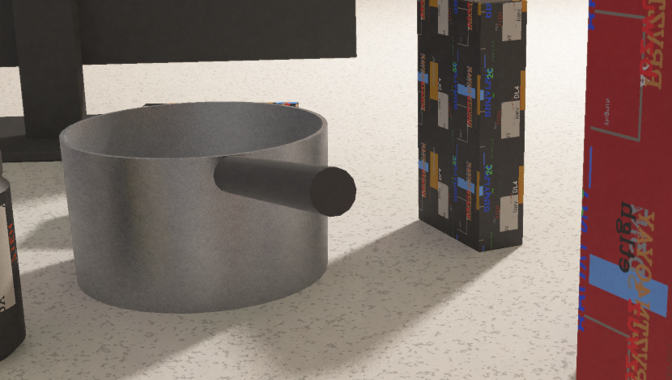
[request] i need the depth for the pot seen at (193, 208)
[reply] 64.7 centimetres.
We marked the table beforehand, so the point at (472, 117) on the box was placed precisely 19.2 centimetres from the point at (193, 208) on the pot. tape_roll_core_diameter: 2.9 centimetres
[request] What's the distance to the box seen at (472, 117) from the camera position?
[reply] The camera is 69.4 centimetres from the box seen at (472, 117).
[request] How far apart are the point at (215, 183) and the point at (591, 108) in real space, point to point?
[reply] Straight line: 30.1 centimetres.
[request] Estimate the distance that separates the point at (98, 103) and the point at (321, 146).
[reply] Straight line: 62.9 centimetres.
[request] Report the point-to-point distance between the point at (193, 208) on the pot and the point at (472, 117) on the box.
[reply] Straight line: 19.2 centimetres.
